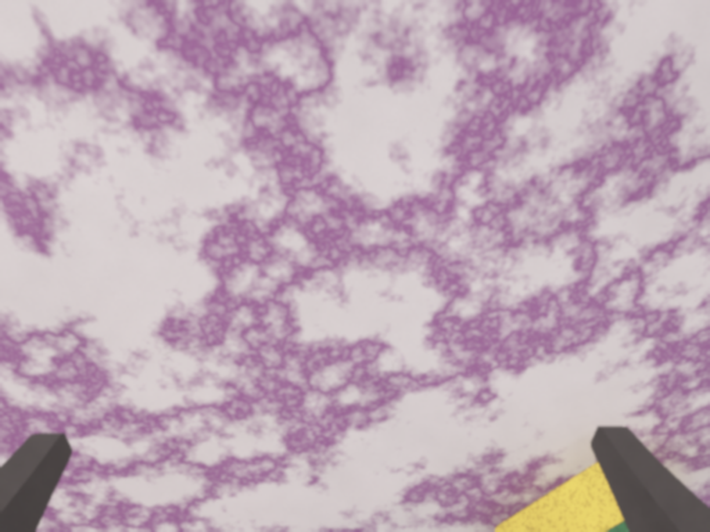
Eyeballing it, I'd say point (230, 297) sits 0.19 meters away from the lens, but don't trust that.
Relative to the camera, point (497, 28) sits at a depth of 0.147 meters.
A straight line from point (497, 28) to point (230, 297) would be 0.141 meters long.
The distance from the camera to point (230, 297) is 0.193 meters.
